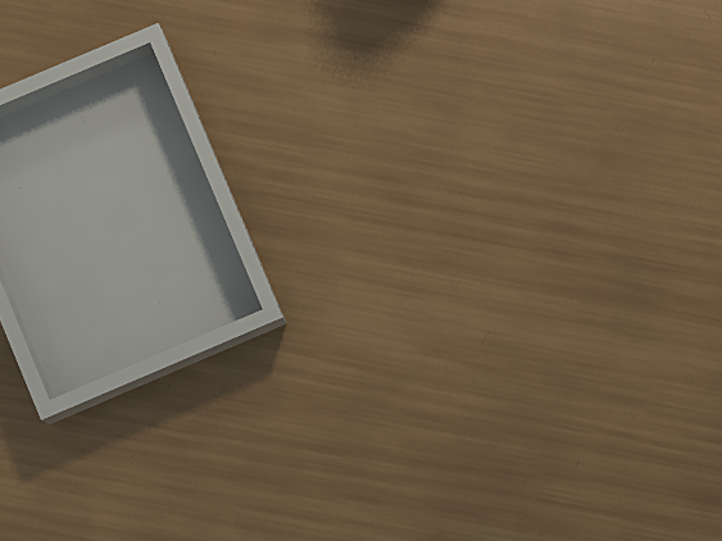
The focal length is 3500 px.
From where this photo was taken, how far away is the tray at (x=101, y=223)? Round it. 161 cm
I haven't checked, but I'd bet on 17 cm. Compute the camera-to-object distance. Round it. 161 cm
